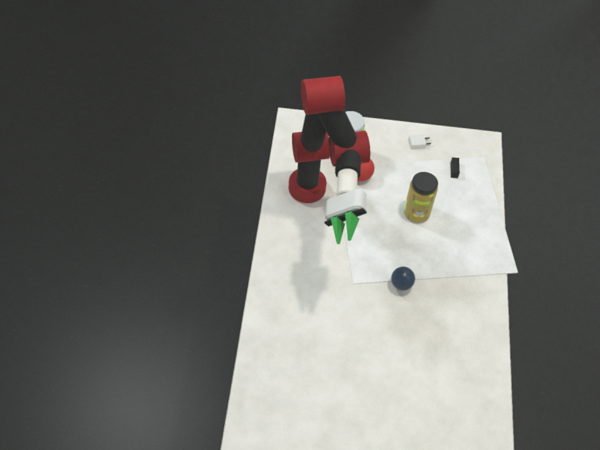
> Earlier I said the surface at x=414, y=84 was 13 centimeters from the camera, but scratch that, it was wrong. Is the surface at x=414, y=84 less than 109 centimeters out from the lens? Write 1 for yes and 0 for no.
0
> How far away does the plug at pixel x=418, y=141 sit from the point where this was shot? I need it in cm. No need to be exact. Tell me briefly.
Seen from the camera, the plug at pixel x=418, y=141 lies at a depth of 219 centimeters.
